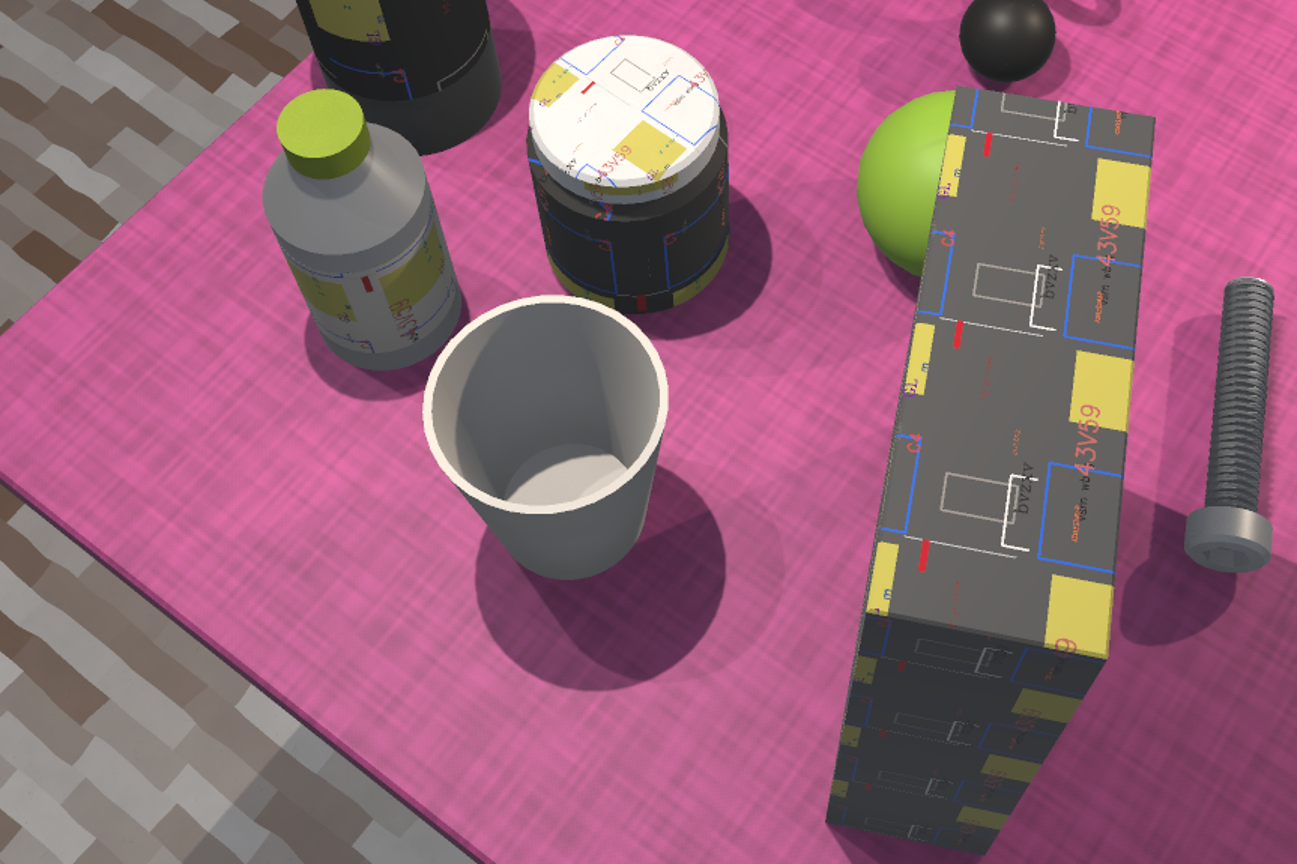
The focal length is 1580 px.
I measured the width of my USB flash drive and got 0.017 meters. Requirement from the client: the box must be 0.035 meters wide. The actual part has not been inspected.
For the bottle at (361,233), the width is 0.057 meters.
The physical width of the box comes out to 0.057 meters.
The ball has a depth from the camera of 0.689 meters.
